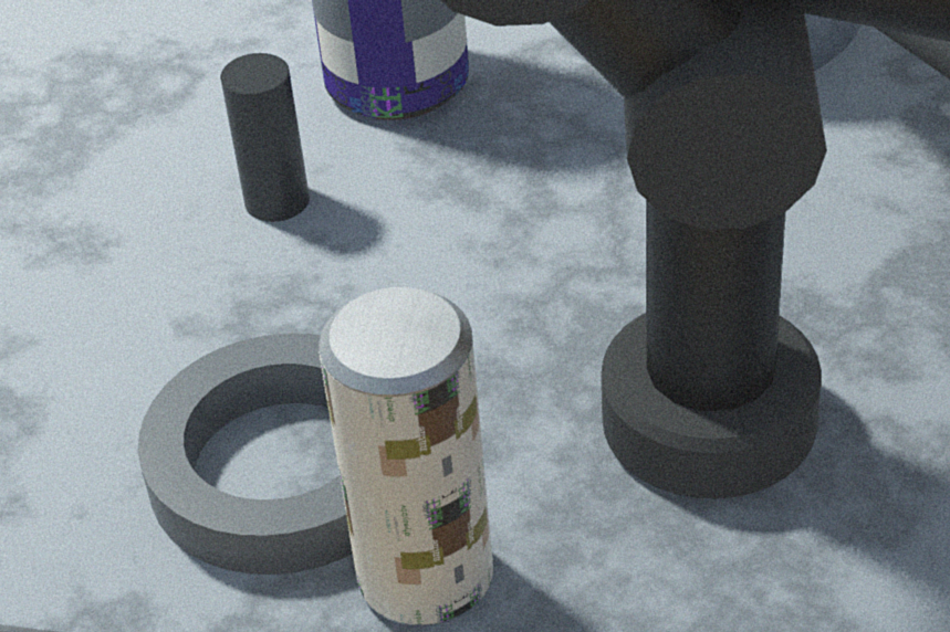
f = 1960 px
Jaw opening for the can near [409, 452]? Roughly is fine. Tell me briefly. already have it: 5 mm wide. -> I think there's been a mix-up: it looks like 5 centimetres, not 5 mm.
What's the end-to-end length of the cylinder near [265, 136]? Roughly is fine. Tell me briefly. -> It comes to about 8 centimetres.
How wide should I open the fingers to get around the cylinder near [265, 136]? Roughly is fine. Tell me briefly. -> Close to 3 centimetres.
